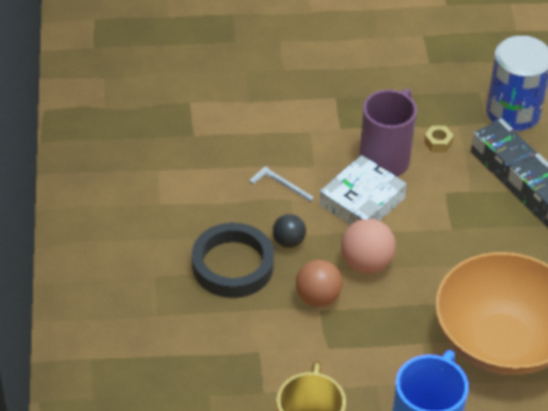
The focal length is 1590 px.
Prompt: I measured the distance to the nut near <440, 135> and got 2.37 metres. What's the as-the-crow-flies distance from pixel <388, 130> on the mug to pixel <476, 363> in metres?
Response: 0.38

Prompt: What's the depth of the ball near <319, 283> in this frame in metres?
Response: 2.11

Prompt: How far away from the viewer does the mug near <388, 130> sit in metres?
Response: 2.24

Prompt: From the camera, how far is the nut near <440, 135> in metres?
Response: 2.37

